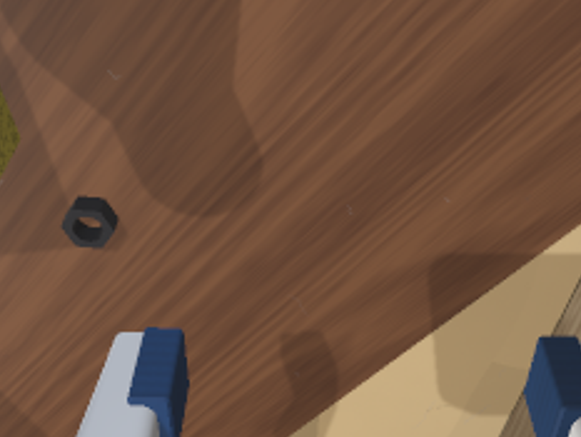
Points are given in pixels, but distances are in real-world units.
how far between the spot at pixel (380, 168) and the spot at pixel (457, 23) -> 43 millimetres.
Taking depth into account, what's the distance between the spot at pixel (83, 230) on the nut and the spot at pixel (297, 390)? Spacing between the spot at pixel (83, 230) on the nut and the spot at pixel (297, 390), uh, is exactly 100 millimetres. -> 100 millimetres.
